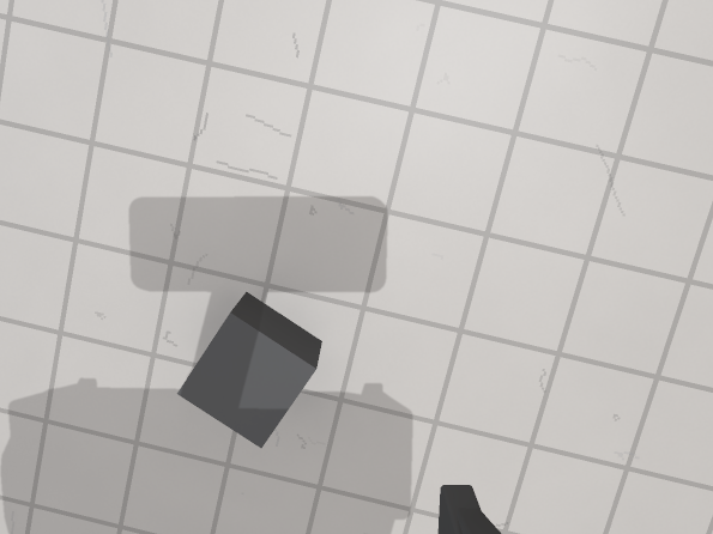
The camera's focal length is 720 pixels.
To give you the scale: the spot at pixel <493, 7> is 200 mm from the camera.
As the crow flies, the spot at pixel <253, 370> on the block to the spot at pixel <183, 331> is 37 mm.
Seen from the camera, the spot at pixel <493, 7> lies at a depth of 200 mm.
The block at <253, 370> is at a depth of 190 mm.
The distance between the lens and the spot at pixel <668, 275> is 212 mm.
